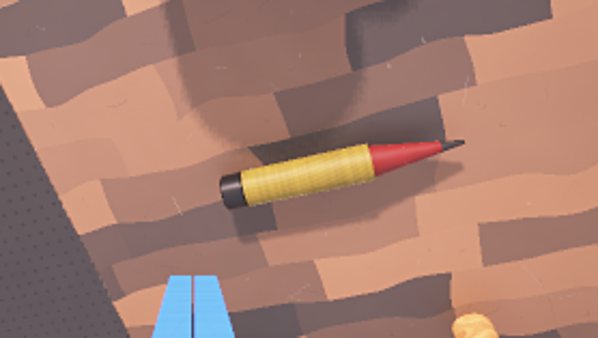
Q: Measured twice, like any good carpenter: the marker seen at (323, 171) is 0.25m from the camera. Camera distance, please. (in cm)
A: 25
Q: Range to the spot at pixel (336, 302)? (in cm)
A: 31
